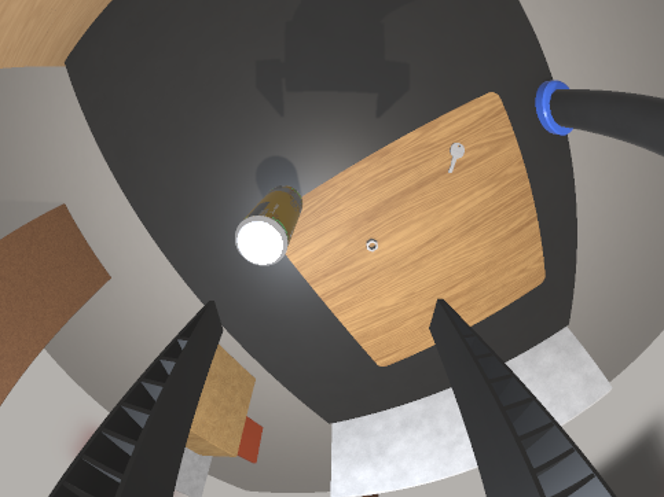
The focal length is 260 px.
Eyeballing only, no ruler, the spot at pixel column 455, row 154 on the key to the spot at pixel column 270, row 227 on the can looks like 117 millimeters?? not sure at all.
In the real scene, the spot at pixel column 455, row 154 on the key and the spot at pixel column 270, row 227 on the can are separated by 268 millimeters, point to point.
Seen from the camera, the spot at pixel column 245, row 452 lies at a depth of 1608 millimeters.
